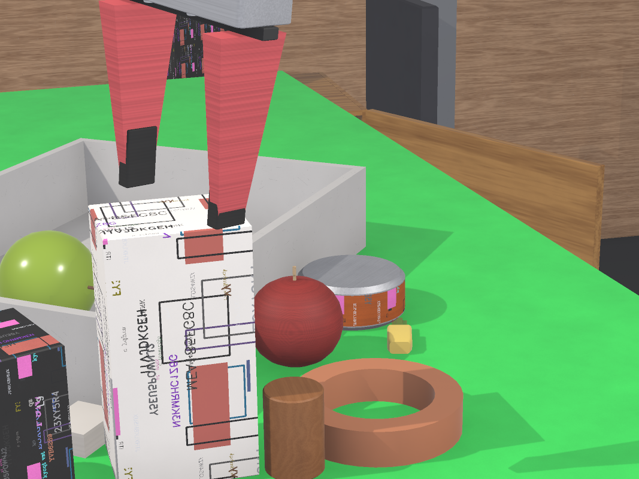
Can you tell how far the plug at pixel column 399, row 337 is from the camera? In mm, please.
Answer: 982
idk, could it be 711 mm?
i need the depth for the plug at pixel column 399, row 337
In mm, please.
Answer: 982
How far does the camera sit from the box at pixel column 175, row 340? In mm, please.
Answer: 767
